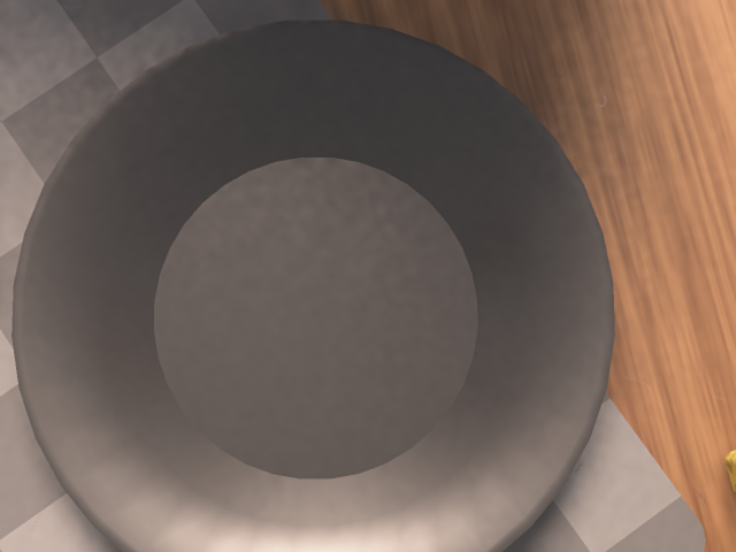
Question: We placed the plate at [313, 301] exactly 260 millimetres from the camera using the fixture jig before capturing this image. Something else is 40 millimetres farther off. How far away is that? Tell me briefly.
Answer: That comes to 300 millimetres.

